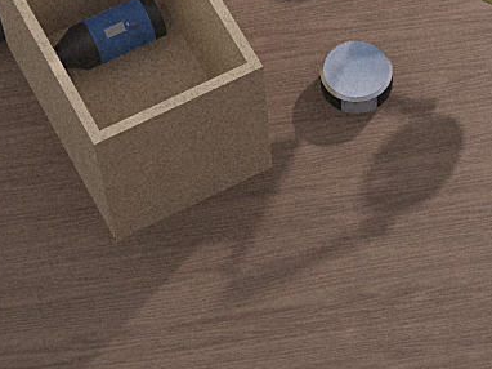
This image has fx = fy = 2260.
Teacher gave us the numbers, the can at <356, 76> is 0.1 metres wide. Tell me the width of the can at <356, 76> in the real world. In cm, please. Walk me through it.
Actual span = 10.0 cm, as given
There's nothing to calculate: the width is 10.0 cm.
